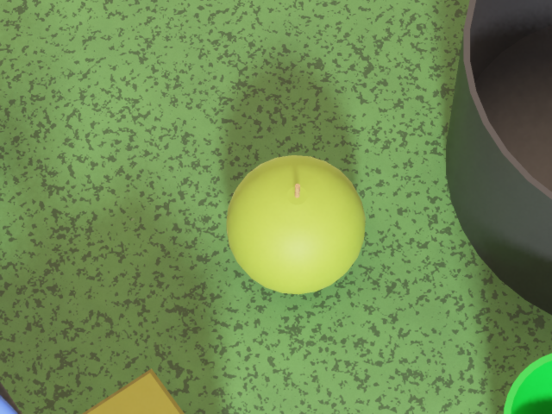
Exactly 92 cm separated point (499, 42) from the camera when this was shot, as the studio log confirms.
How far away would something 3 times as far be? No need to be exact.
276 cm
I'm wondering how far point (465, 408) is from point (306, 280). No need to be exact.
10 cm
